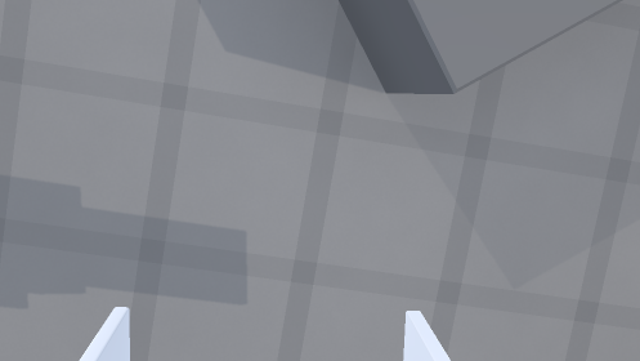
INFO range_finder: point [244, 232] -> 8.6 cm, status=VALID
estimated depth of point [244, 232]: 8.6 cm
